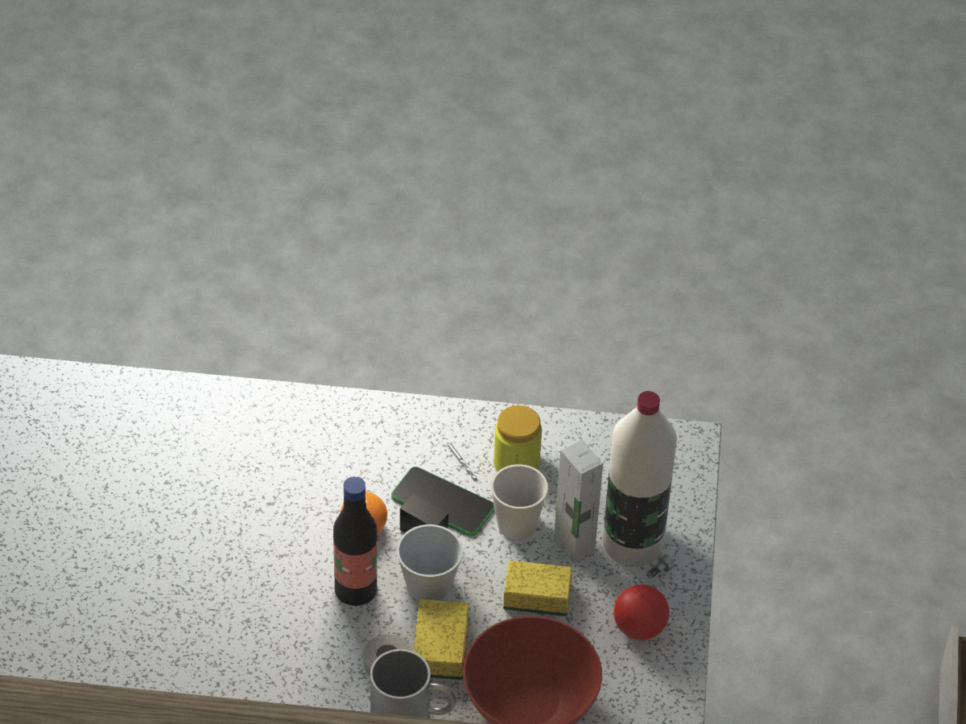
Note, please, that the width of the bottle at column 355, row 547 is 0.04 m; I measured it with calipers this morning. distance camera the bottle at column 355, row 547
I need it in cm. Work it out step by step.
True size ≈ 4.0 cm (from the question)
Edges: (333, 540), (377, 540)
Apparent size = 377 - 333 = 44 px
Focal length ≈ 2680 px
Depth = focal length · true size / apparent size = 2680 · 4.0 / 44 = 243.6 cm
